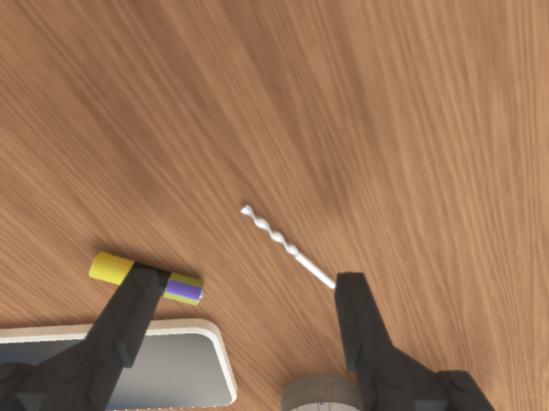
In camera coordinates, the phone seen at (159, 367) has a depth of 7 inches.
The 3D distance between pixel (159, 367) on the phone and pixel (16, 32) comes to 6 inches.
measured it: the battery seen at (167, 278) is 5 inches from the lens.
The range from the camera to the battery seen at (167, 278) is 5 inches.
